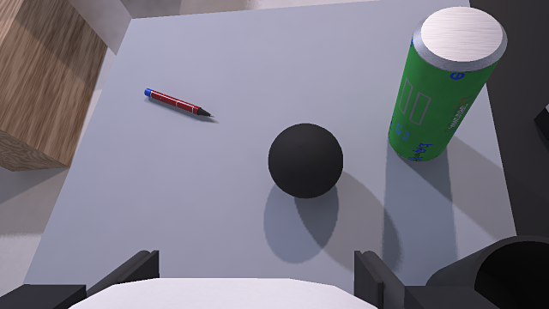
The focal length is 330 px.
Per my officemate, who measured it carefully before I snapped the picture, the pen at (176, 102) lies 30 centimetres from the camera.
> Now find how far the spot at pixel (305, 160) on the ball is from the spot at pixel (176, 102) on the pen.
15.5 centimetres
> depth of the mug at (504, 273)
18.3 centimetres
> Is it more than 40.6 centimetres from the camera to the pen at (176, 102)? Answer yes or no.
no
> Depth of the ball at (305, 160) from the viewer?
20.3 centimetres
